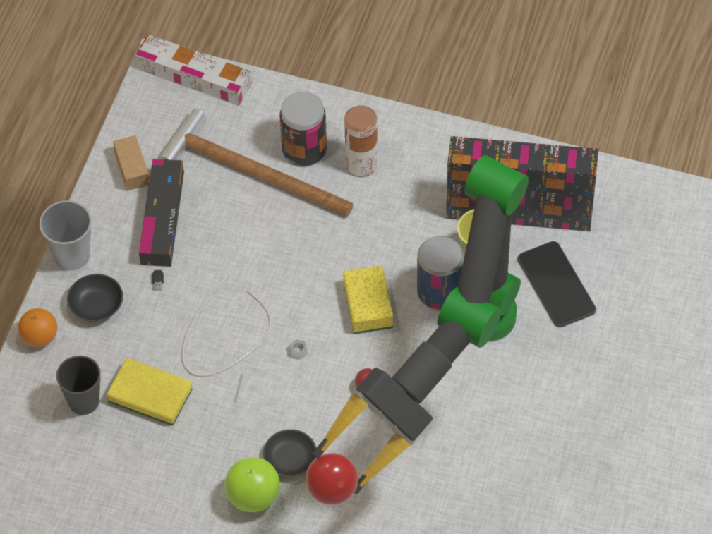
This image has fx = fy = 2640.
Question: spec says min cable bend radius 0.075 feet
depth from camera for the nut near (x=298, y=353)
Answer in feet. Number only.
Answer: 13.6

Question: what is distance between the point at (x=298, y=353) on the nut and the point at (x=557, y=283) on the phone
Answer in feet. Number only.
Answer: 1.4

